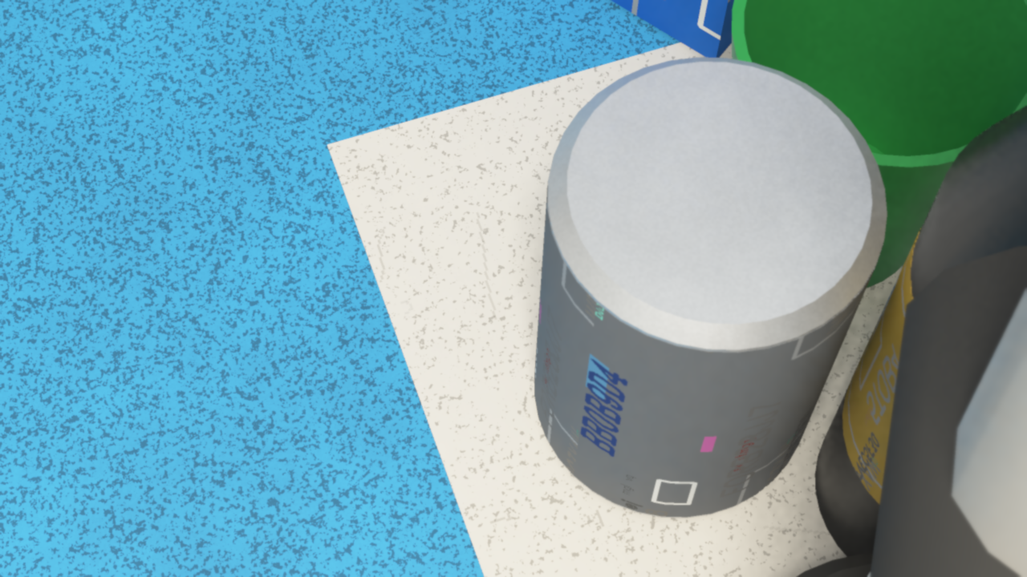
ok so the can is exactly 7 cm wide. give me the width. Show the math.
True size = 7.0 cm (from the question)
Answer: 7.0 cm
